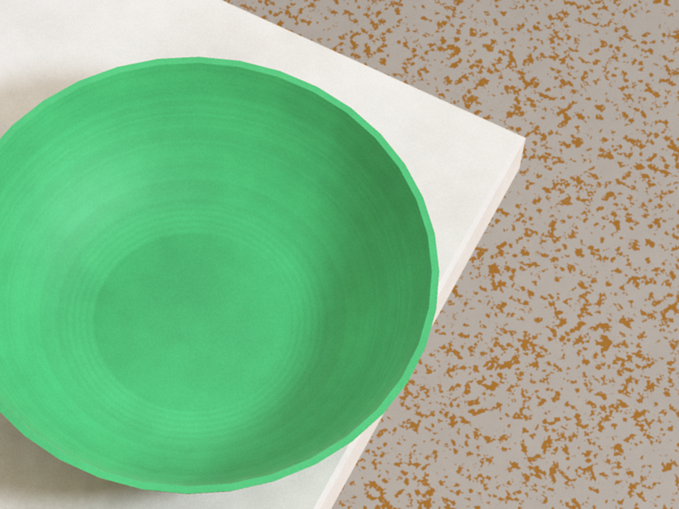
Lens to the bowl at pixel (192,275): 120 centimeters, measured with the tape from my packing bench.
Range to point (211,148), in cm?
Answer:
121.1 centimeters
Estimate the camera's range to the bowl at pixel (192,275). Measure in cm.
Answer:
120 centimeters
